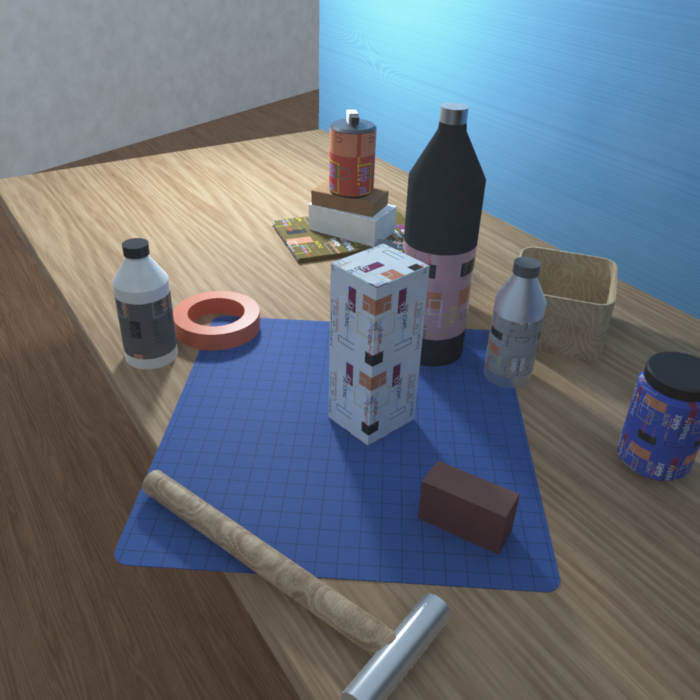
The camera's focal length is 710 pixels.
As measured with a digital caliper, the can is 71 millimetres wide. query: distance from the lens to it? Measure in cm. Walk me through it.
Actual size = 7.1 cm (from the question)
Edge pixels: (330, 157), (374, 158)
Size in pixels = sqrt((374 - 330)^2 + (158 - 157)^2) = 44 px
Distance = focal length * actual size / size in pixels = 710 * 7.1 / 44 = 114.6 cm
